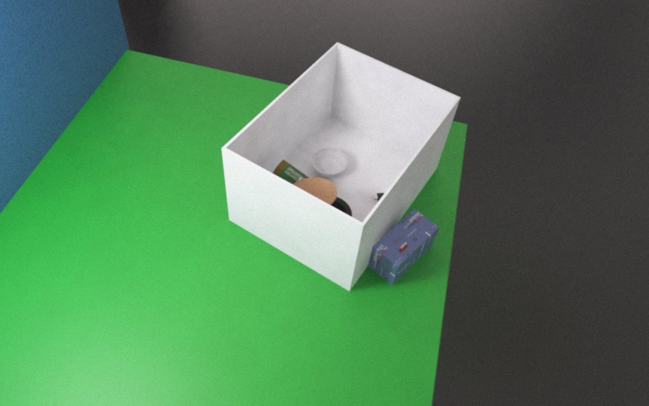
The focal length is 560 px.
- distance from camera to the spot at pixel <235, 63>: 2.552 m
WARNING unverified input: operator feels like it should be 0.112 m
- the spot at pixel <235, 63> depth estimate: 2.552 m
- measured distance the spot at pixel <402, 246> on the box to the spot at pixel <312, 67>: 0.421 m
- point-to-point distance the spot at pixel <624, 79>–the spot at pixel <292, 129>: 2.109 m
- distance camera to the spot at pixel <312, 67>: 1.187 m
